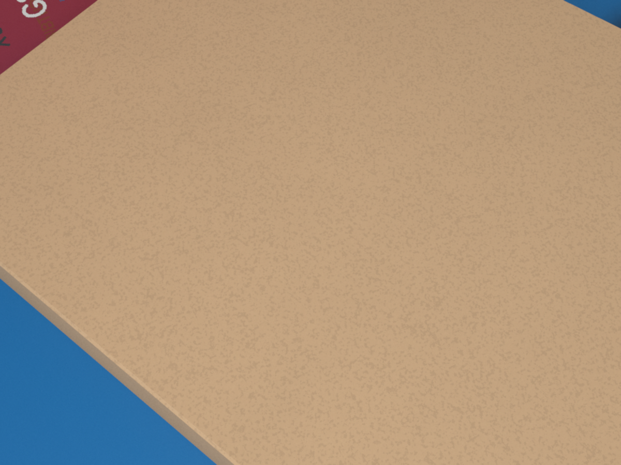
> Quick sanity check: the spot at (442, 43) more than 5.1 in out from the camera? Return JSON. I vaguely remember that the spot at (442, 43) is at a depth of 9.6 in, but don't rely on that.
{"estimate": true}
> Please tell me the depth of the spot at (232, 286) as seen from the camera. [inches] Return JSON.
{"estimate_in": 6.5}
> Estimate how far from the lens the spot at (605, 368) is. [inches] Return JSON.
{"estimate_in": 6.2}
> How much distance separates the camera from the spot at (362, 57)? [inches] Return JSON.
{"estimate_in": 8}
